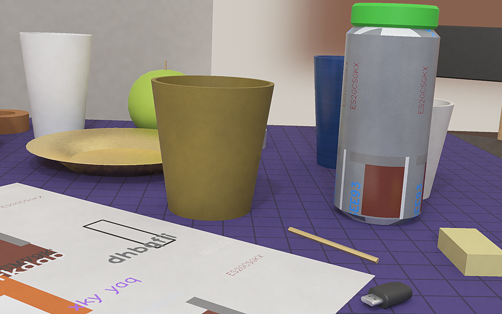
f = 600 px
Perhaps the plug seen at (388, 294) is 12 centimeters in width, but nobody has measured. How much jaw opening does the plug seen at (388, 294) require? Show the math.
Distance from the camera ≈ 29.1 cm
Edges: (383, 284), (390, 307)
Size in pixels = √((390 - 383)² + (307 - 284)²) = 24 px
True size = distance from the camera · size in pixels / focal length = 29.1 · 24 / 600 = 1.2 cm
